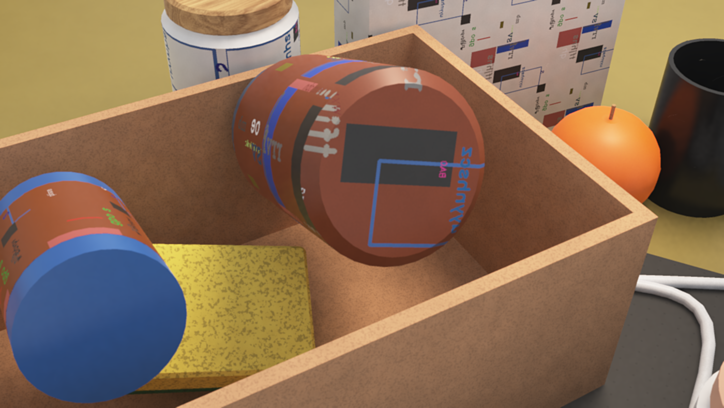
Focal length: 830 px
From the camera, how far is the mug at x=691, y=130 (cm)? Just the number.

51.3

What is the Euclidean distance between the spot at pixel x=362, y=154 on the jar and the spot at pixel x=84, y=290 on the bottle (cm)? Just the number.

11.9

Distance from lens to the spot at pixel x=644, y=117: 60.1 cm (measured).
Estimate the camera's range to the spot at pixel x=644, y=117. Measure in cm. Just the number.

60.1

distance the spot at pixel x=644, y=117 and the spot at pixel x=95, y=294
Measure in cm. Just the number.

44.4

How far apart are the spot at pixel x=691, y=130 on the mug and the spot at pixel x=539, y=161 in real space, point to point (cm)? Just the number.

14.1

